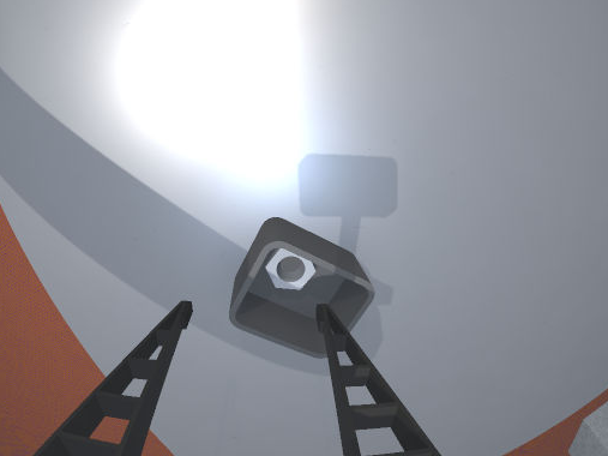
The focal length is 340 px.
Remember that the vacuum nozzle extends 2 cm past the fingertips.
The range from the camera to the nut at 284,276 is 30.7 cm.
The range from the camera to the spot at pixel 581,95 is 29.2 cm.
